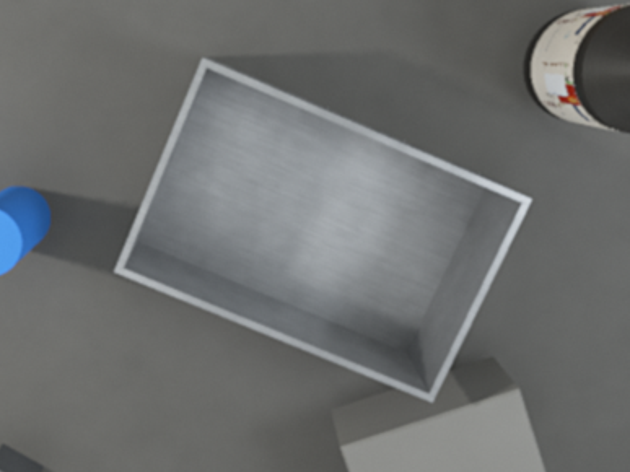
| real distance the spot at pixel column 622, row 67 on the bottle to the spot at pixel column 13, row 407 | 16 in |
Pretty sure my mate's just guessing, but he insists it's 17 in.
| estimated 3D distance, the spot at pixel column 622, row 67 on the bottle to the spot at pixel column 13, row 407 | 16 in |
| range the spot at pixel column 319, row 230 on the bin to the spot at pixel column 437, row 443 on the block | 6 in |
